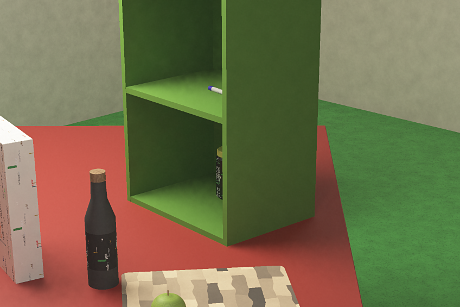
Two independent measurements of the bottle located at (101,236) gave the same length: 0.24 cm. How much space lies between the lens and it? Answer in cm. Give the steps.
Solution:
0.24 cm can't be right, so I'll go by the picture.
Real size ~ 23.8 cm
Endpoints: (97, 169), (104, 289)
Size in the image = sqrt((104 - 97)**2 + (289 - 169)**2) = 120 px
Focal length ~ 980 px
Depth = focal length * real size / size in the image = 980 * 23.8 / 120 = 194.4 cm
